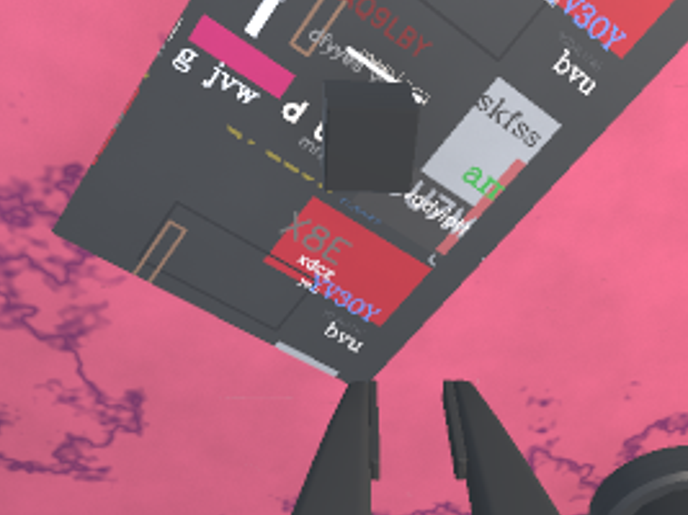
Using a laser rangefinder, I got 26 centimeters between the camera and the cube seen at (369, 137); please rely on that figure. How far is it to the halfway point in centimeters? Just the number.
13
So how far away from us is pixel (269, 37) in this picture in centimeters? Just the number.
27.3
